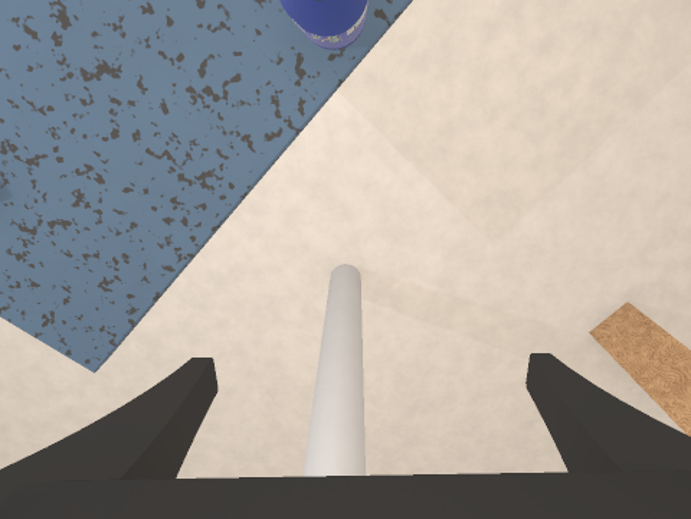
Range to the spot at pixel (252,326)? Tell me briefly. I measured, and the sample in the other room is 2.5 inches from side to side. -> 51.5 inches.
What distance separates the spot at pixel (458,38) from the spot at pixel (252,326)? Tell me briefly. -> Estimated: 38.3 inches.
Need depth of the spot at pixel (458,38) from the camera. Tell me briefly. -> Estimated at 39.2 inches.
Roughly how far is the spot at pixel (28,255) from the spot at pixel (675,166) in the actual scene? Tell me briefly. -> About 55.2 inches.
